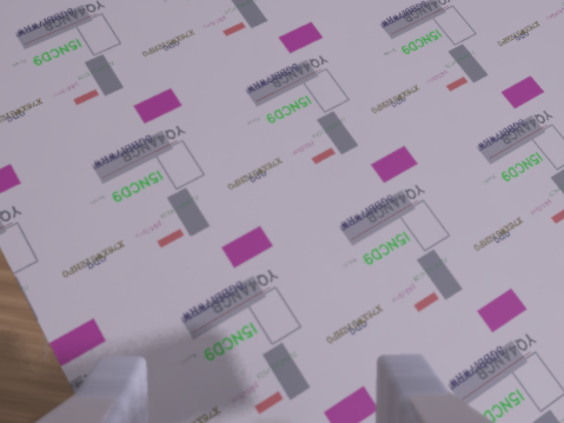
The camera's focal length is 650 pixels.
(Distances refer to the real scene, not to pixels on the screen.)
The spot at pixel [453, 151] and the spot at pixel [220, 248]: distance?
3.1 in.

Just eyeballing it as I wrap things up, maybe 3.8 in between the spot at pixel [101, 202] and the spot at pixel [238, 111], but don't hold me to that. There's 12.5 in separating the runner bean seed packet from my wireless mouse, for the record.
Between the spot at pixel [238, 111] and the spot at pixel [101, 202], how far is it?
1.9 in.

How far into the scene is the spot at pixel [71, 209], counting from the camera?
7 in.

